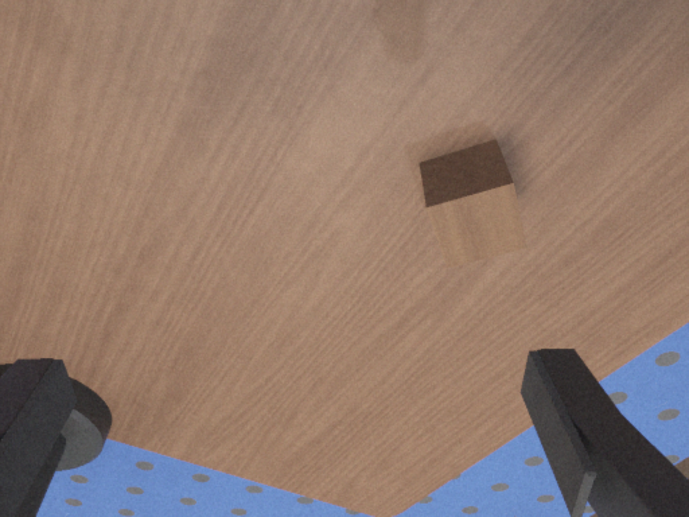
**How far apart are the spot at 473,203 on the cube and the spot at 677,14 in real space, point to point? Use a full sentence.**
As the crow flies, the spot at 473,203 on the cube to the spot at 677,14 is 9.3 centimetres.

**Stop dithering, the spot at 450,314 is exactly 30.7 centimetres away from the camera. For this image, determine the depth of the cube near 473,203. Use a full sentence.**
The range from the camera to the cube near 473,203 is 21.6 centimetres.

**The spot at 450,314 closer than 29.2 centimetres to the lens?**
No

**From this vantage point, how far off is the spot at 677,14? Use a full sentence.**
Measured from the camera, the spot at 677,14 is 20.1 centimetres away.

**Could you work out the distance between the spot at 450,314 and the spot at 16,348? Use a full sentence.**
The 3D distance between the spot at 450,314 and the spot at 16,348 comes to 25.9 centimetres.

